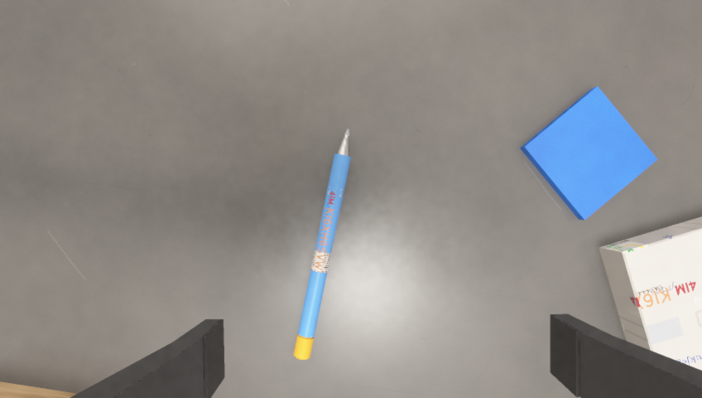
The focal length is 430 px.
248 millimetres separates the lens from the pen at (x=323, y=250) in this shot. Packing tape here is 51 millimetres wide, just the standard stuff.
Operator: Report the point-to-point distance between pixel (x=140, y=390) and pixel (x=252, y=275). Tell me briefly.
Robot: 156 millimetres
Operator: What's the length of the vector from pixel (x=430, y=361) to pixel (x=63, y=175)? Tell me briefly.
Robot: I get 246 millimetres.
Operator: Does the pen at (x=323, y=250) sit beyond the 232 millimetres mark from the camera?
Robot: Yes
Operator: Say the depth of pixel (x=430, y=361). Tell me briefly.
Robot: The depth is 259 millimetres.
